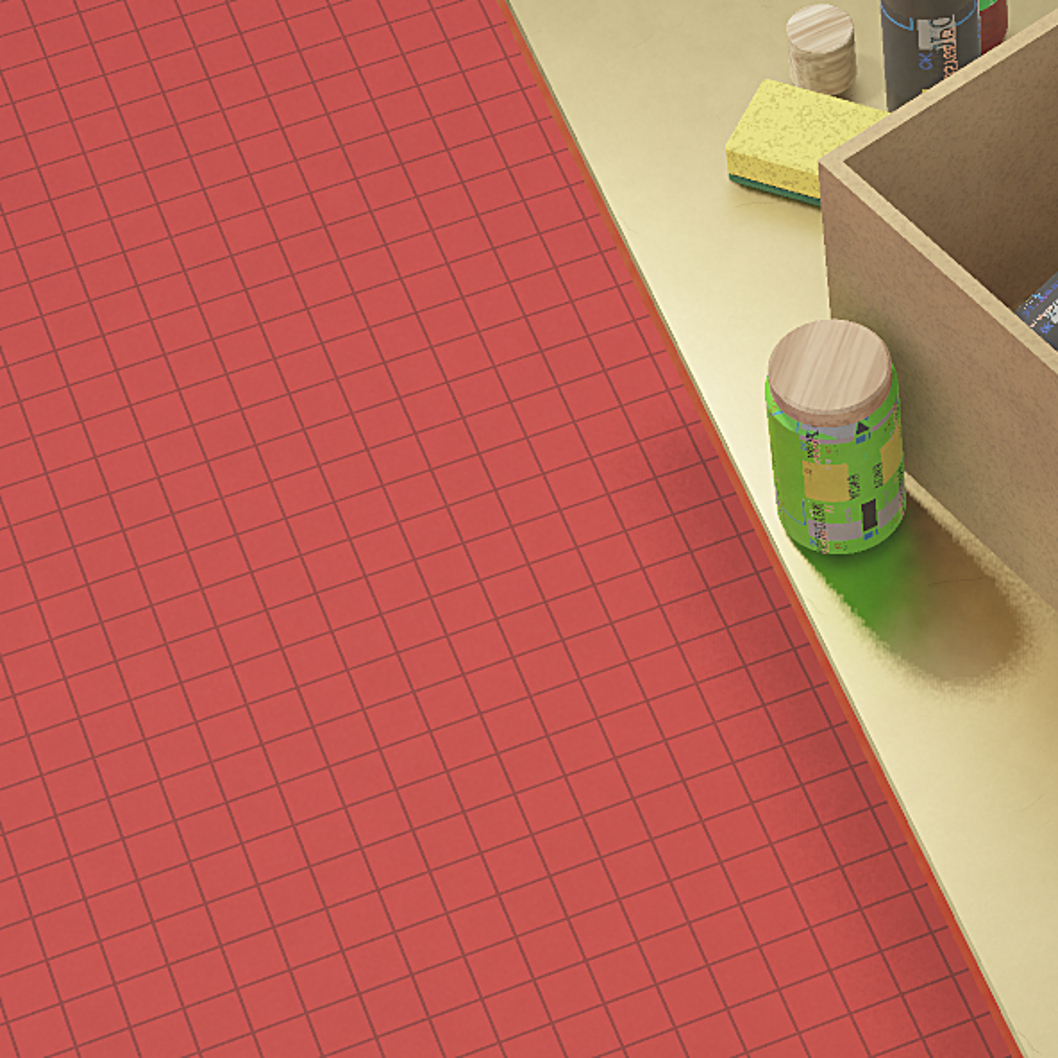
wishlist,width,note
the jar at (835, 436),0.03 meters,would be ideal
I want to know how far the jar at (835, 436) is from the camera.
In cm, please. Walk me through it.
True size ≈ 7.3 cm
Edges: (771, 441), (902, 432)
Size in the image = sqrt((902 - 771)^2 + (441 - 432)^2) = 131 px
Focal length ≈ 4530 px
Distance from the camera = focal length * true size / size in the image = 4530 * 7.3 / 131 = 252.4 cm
